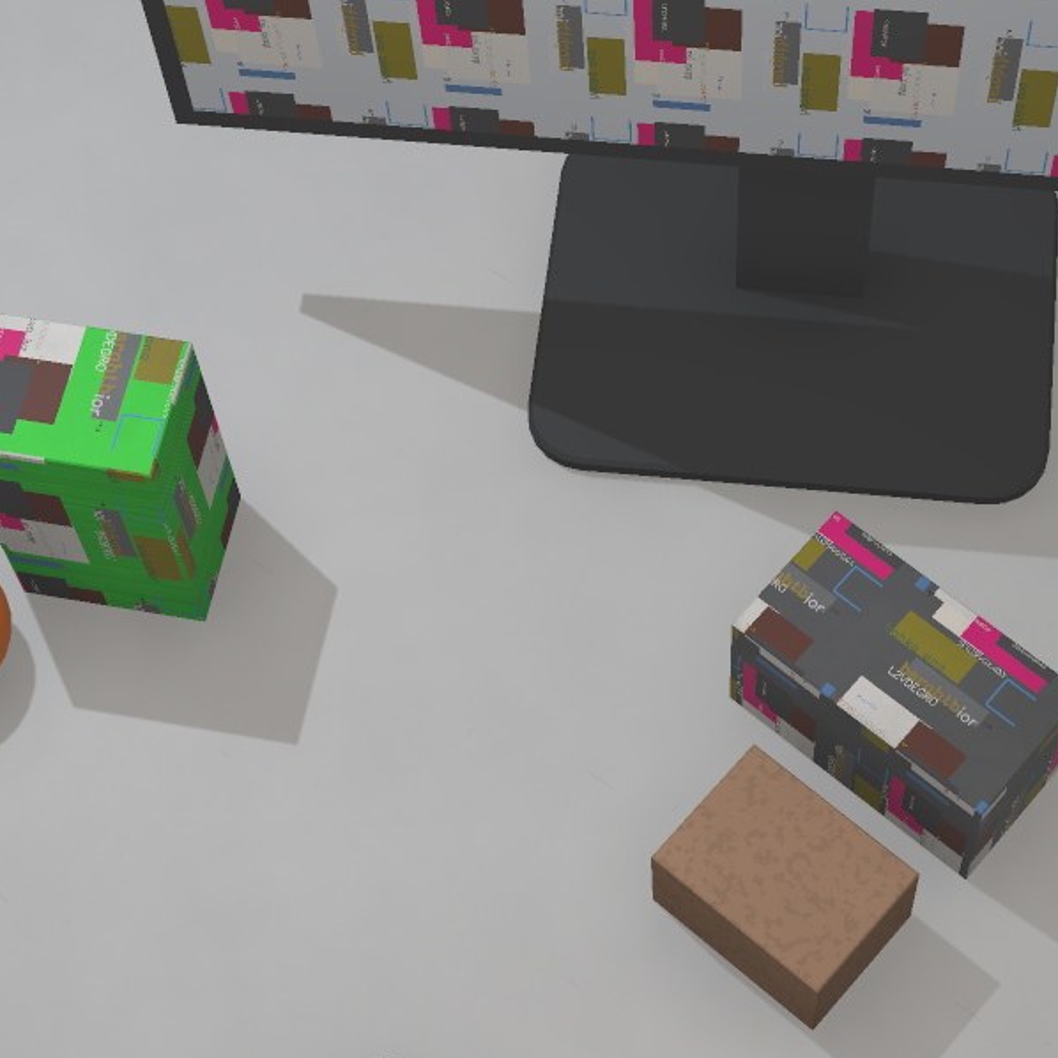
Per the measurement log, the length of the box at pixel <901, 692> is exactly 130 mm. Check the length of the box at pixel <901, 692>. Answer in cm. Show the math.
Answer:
True size = 13.0 cm (given)
So the length is 13.0 cm.
